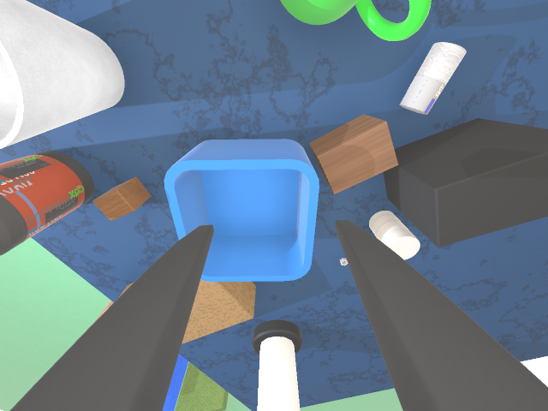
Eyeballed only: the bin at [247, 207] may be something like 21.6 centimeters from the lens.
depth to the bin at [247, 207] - 26.6 centimeters
